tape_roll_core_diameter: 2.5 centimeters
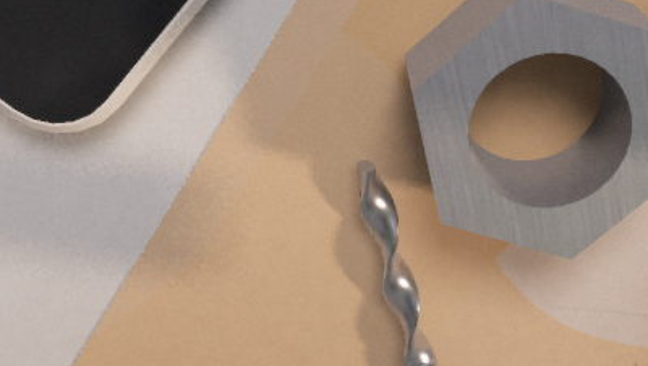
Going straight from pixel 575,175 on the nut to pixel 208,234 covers 5.4 centimeters.
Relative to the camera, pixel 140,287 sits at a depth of 17.4 centimeters.
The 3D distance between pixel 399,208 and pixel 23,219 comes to 5.5 centimeters.
